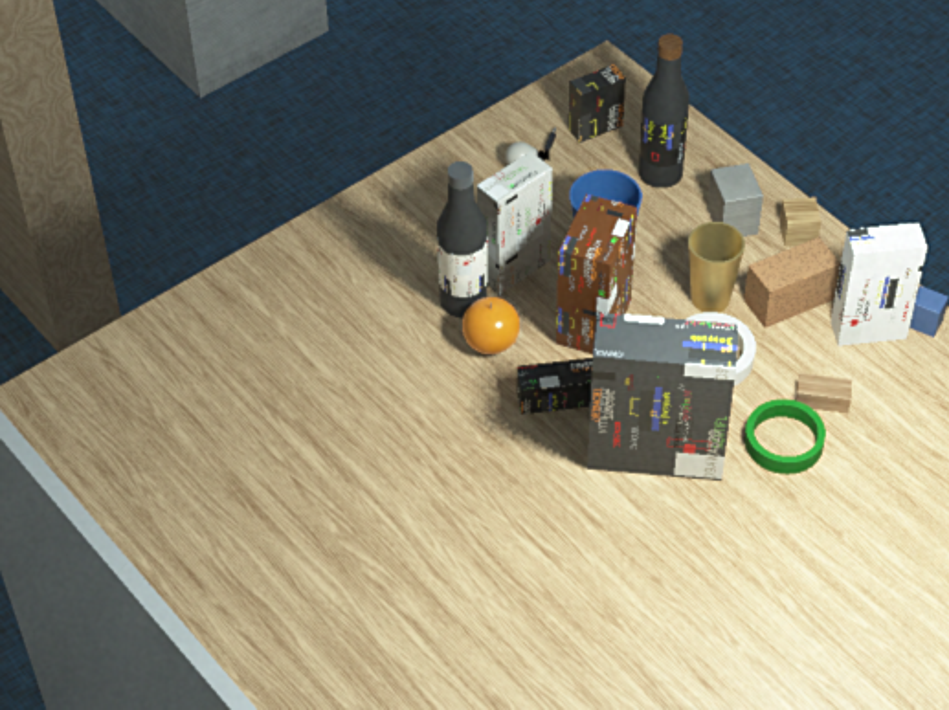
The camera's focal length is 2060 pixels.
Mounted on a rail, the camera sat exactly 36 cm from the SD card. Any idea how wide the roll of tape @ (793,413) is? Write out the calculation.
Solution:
Distance ≈ 241.6 cm
Endpoints: (746, 436), (825, 436)
Span in the image = 825 - 746 = 79 px
Actual span = distance · span in the image / focal length = 241.6 · 79 / 2060 = 9.3 cm
